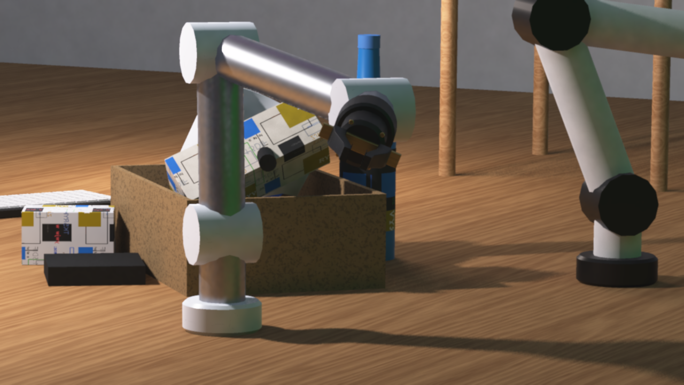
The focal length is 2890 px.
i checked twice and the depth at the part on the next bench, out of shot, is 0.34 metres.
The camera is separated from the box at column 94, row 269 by 3.64 metres.
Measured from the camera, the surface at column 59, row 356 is 3.16 metres away.
